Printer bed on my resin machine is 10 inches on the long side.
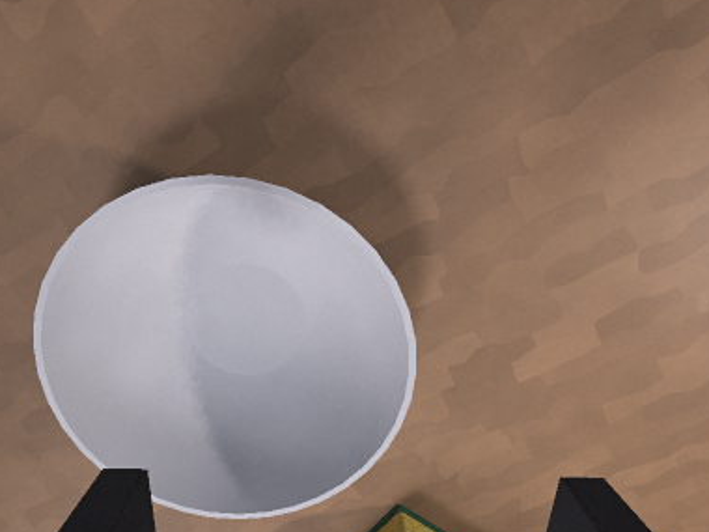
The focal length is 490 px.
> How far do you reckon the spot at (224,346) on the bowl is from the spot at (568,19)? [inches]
8.4
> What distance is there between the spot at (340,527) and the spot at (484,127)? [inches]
9.5
